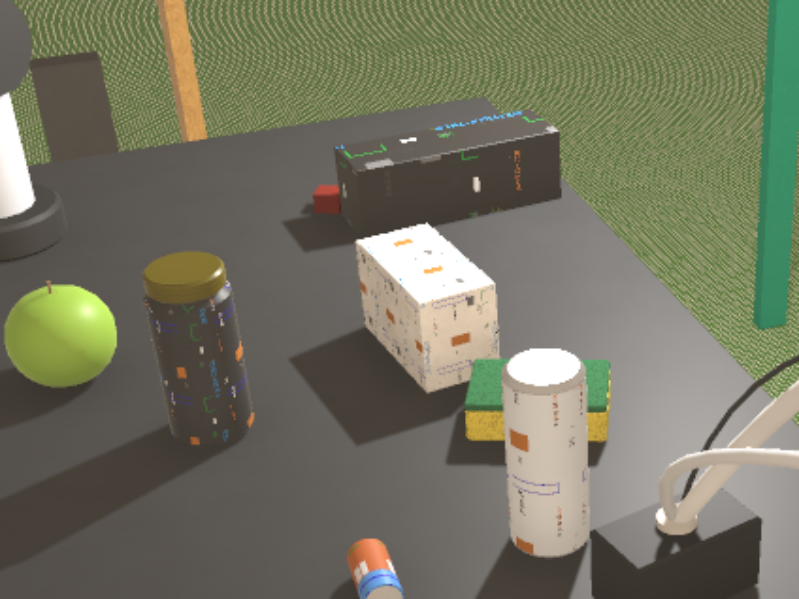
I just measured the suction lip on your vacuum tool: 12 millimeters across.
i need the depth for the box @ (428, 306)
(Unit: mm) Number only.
1086
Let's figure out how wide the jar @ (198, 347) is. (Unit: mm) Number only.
59
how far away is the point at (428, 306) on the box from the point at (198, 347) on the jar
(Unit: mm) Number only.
173
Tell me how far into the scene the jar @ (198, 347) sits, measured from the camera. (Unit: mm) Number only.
1013
